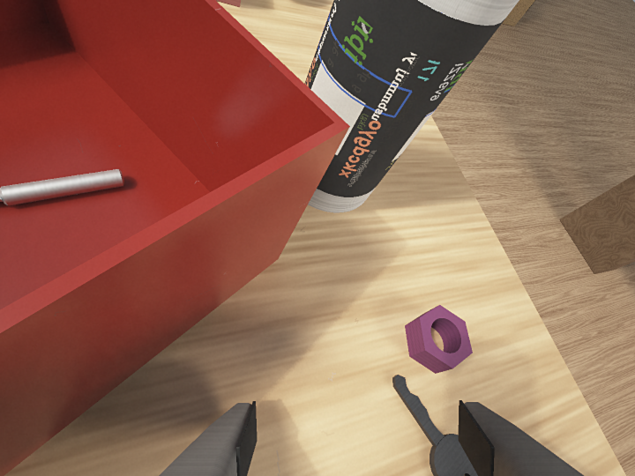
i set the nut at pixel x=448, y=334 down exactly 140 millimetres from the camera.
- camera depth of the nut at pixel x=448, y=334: 140 millimetres.
